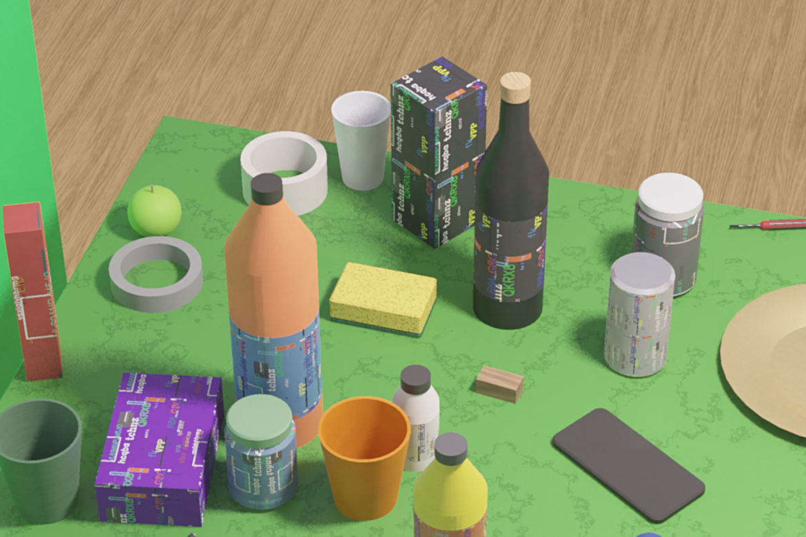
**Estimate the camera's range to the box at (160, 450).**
218 cm

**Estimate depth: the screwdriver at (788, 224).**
251 cm

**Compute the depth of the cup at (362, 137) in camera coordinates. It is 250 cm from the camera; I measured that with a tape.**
250 cm

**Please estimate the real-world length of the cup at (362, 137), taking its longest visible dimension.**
11 cm

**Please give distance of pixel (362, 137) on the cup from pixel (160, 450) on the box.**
50 cm

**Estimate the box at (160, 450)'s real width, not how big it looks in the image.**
11 cm

